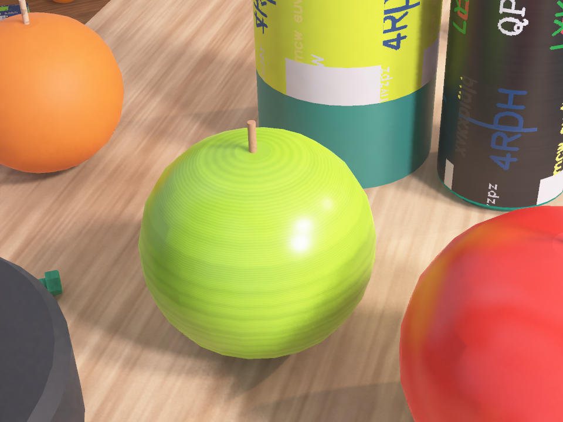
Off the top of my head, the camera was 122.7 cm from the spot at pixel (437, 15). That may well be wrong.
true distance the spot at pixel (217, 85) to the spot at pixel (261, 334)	21 cm.
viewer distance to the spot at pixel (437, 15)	36.8 cm.
